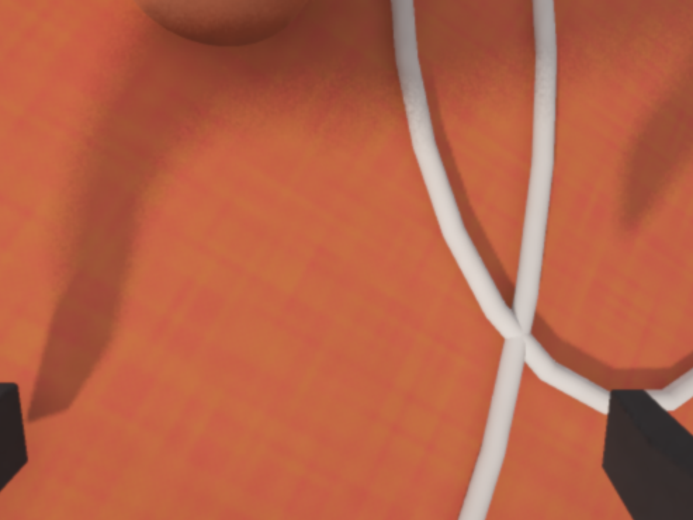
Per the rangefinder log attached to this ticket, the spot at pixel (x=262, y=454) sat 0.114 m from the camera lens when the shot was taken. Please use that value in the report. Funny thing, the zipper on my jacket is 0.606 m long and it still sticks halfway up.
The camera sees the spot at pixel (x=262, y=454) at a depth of 0.114 m.
